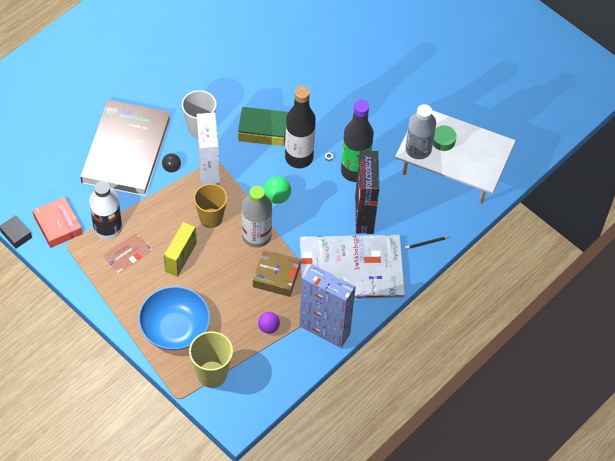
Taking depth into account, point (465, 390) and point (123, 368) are 1.44 m apart.
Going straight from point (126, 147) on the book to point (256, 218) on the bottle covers 0.37 m.
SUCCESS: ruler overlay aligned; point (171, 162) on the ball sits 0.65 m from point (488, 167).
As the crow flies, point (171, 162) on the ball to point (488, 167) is 0.65 m.
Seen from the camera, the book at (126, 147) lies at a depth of 3.33 m.
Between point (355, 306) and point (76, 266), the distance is 0.56 m.
